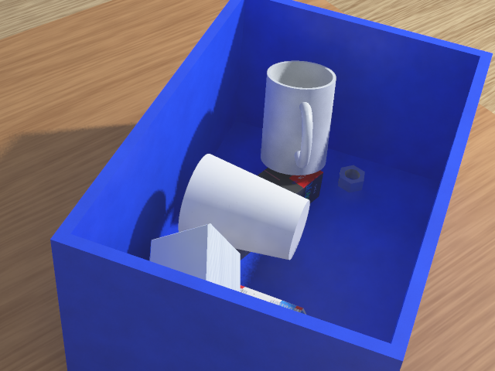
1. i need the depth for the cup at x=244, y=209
It's 0.74 meters away.
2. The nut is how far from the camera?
Looks like 0.93 meters.
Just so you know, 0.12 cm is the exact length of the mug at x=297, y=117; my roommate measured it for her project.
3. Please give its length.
I think there's been a mix-up: it looks like 0.12 meters, not 0.12 cm.
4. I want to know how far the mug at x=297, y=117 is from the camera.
Somewhere near 0.82 meters.
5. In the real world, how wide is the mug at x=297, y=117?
Around 0.07 meters, I'd say.
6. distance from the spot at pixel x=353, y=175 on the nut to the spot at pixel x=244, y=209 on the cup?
They're about 0.22 meters apart.
